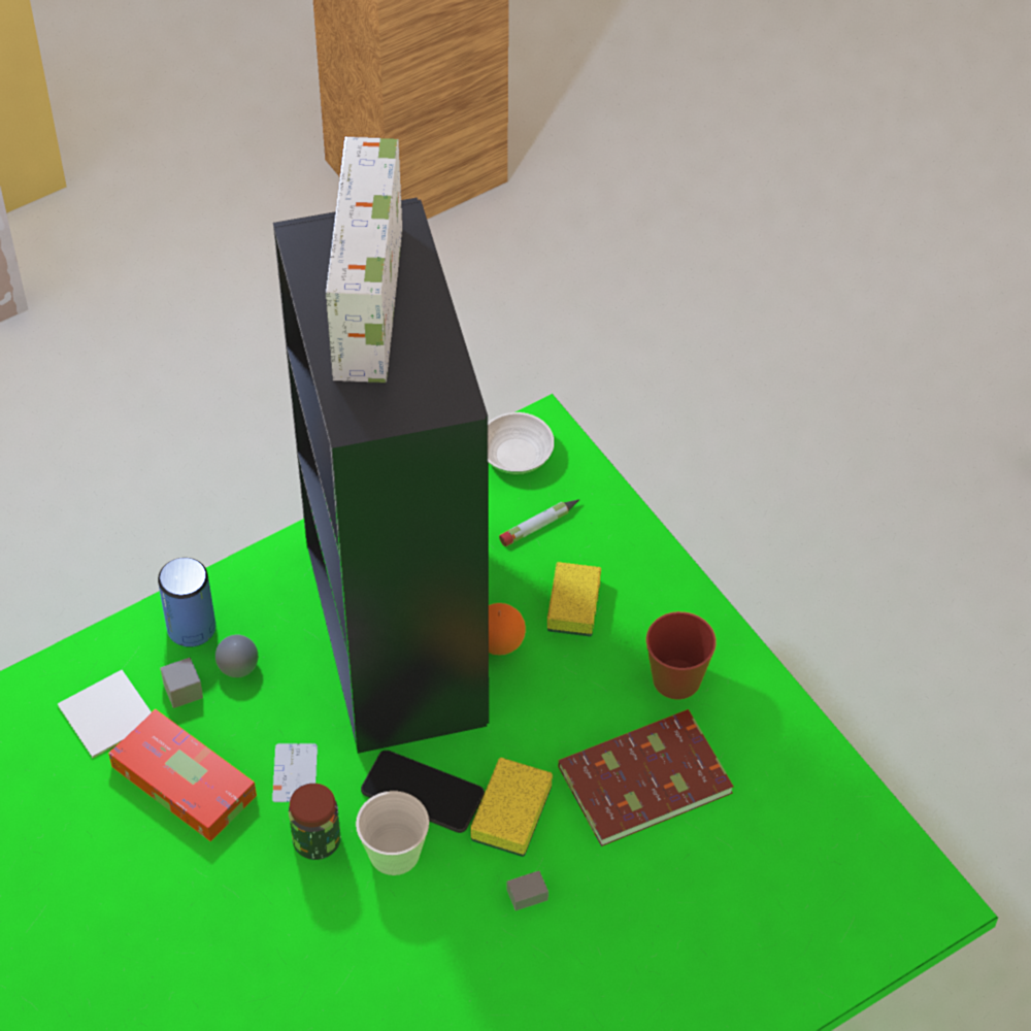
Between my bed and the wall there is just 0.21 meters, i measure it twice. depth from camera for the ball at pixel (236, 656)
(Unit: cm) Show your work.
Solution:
Real span ≈ 5.5 cm
Edge pixels: (215, 656), (258, 656)
Span in pixels = 258 - 215 = 43 px
Focal length ≈ 2470 px
Depth = focal length · real span / span in pixels = 2470 · 5.5 / 43 = 315.9 cm
